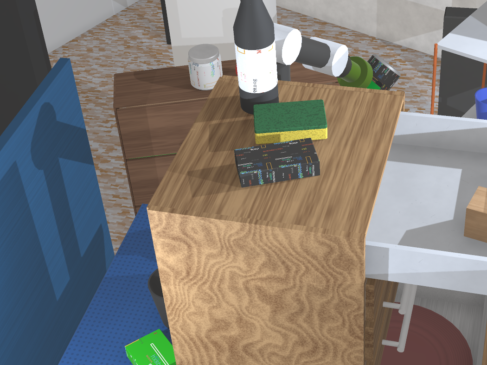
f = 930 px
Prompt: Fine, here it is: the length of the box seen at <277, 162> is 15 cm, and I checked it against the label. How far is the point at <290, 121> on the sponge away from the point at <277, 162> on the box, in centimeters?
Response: 13 centimetres

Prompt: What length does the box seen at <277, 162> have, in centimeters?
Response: 15 centimetres

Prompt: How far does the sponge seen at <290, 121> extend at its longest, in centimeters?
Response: 14 centimetres

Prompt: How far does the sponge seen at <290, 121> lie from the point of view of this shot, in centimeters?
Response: 180 centimetres

